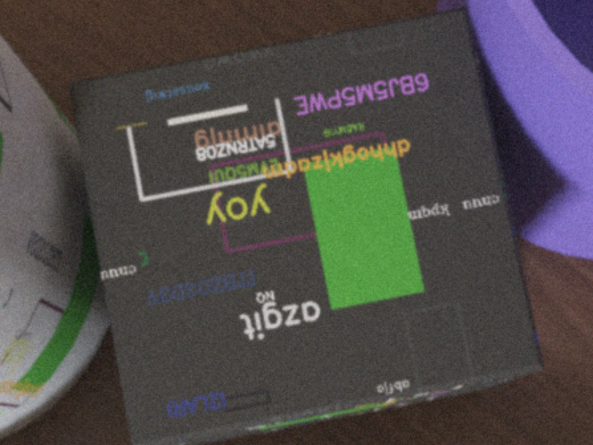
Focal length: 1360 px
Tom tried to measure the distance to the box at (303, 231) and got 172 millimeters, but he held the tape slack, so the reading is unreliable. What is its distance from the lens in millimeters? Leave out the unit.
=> 214
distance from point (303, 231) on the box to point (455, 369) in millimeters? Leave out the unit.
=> 32
